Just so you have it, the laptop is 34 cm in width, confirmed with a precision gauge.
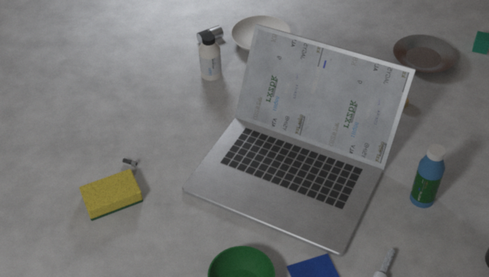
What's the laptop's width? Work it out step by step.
True size: about 34.0 cm (your figure)
Answer: 34.0 cm
